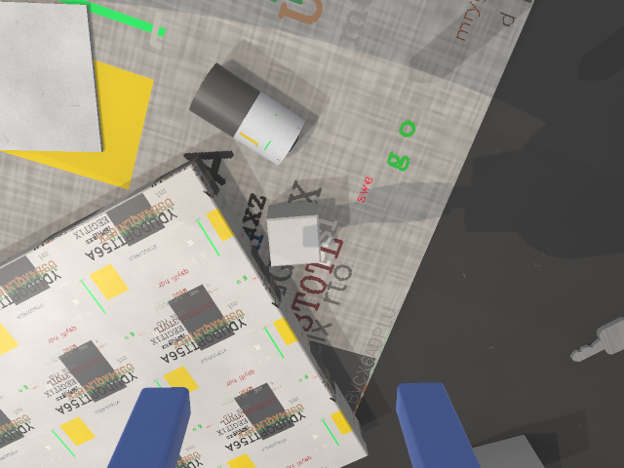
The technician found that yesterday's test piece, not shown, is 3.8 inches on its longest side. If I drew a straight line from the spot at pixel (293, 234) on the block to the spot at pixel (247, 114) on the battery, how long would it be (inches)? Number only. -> 2.5
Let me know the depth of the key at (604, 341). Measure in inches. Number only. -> 12.4
